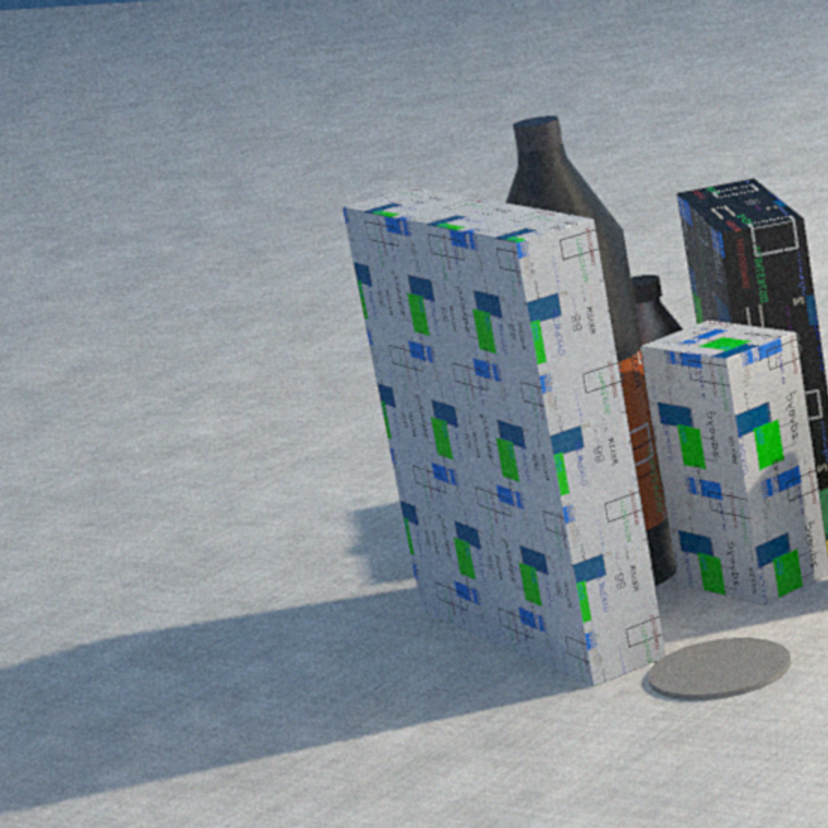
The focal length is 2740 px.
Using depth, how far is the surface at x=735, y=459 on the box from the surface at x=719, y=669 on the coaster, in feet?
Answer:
0.5 feet.
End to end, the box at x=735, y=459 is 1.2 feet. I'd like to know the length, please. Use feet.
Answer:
1.2 feet.
